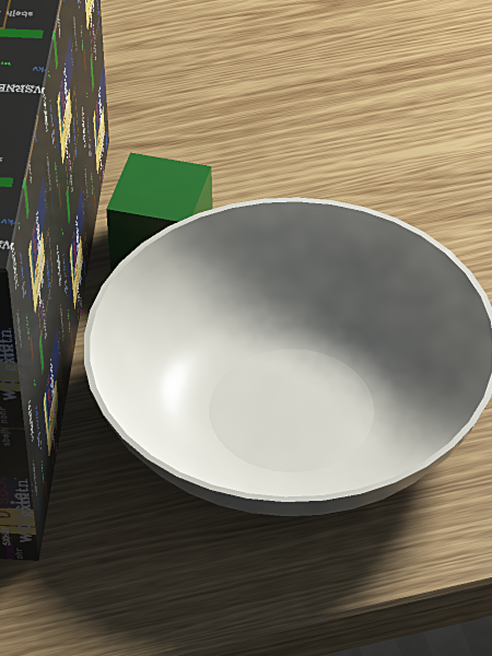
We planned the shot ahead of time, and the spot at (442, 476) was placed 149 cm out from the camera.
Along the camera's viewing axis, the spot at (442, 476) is 149 cm out.
